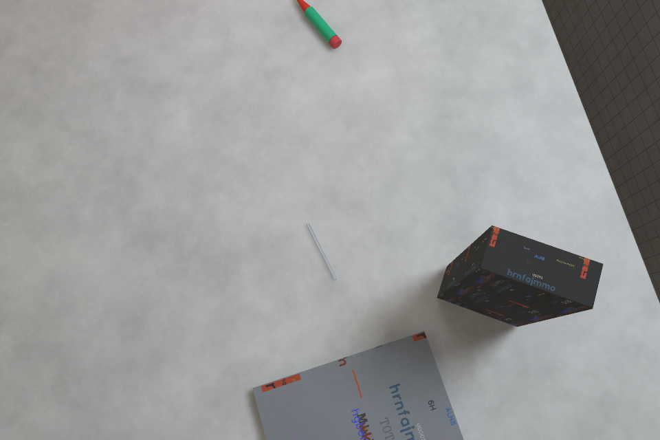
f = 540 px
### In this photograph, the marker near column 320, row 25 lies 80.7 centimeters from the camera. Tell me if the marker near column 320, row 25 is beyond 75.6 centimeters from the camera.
yes

